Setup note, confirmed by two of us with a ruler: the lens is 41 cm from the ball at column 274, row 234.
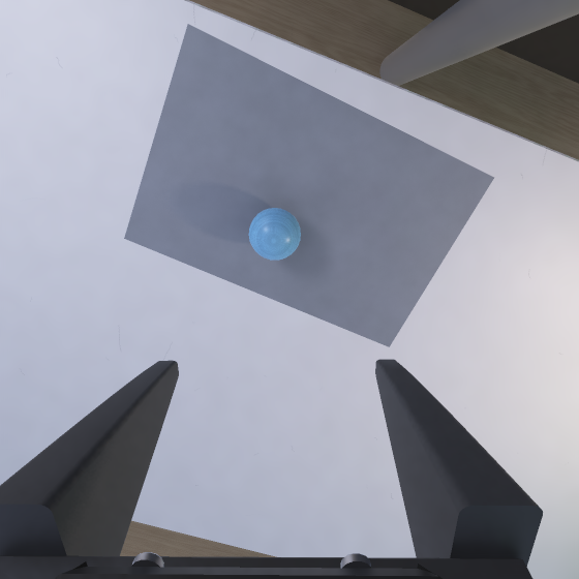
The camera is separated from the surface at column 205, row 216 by 46 cm.
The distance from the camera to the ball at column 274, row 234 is 41 cm.
